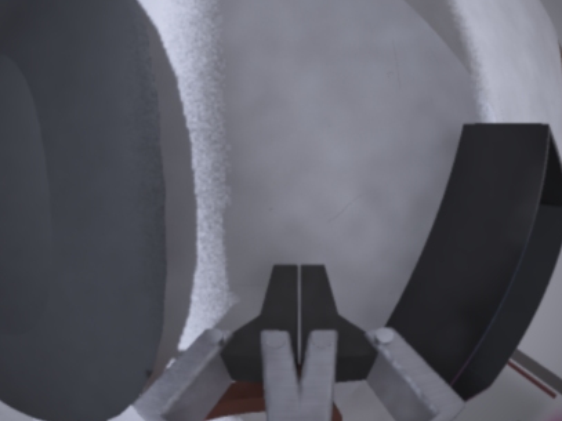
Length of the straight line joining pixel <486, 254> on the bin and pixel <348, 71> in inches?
3.7
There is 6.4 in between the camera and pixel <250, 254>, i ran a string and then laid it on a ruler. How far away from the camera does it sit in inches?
6.4
